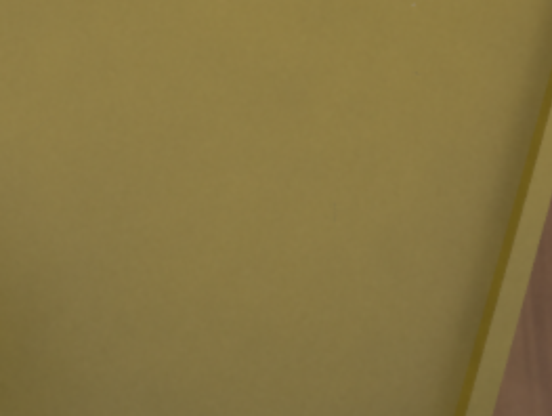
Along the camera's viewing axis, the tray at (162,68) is 6 inches out.
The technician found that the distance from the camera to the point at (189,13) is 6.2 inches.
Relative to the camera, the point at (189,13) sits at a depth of 6.2 inches.
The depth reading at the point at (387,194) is 6 inches.
